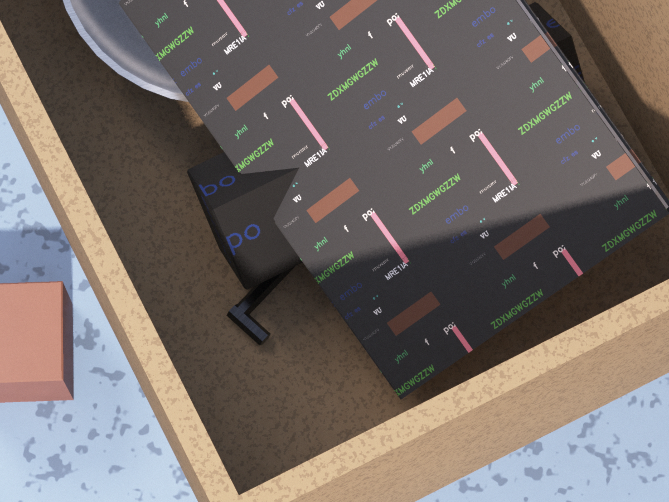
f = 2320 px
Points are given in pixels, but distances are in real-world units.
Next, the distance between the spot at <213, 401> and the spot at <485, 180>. about 16.1 cm
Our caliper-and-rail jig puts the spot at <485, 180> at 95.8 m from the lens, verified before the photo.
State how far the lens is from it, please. Roughly 95.8 cm. The 95.8 m figure must have the wrong number or unit.
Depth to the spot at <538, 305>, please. about 102.9 cm
